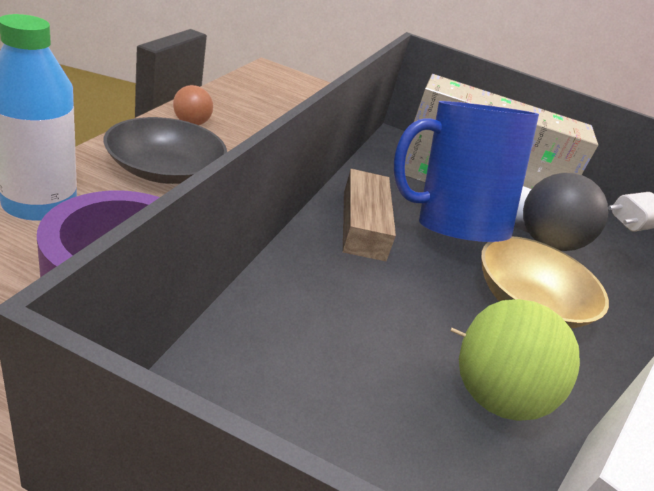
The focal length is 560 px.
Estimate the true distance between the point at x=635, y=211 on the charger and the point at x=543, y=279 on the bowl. 10 centimetres
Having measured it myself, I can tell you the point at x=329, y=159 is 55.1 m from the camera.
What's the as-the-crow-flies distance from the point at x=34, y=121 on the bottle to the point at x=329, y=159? 26.4 centimetres
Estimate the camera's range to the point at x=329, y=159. 55.1 m can't be right. It looks like about 55.1 centimetres.
